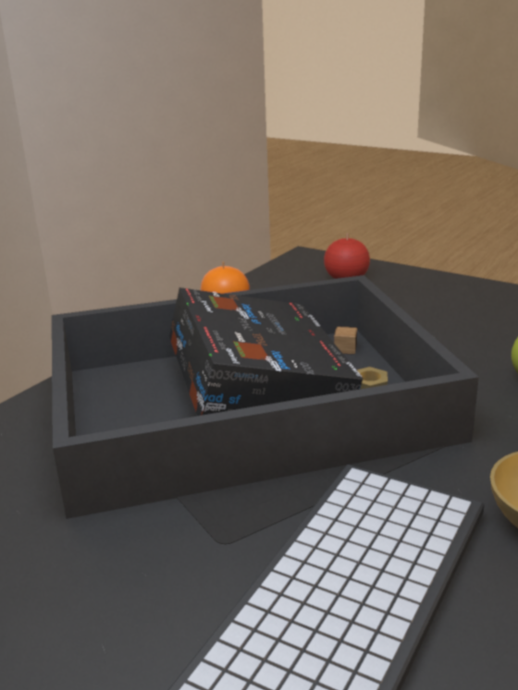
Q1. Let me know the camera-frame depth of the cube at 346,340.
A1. The cube at 346,340 is at a depth of 36.2 inches.

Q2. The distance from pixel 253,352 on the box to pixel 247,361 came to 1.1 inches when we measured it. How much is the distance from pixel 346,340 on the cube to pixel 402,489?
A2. As the crow flies, pixel 346,340 on the cube to pixel 402,489 is 11.9 inches.

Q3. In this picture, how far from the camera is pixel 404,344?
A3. Pixel 404,344 sits 33.5 inches from the camera.

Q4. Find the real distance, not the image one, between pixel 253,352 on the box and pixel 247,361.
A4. A string stretched from pixel 253,352 on the box to pixel 247,361 would measure 1.1 inches.

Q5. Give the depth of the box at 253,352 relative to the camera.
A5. The z-distance from the camera to the box at 253,352 is 29.3 inches.

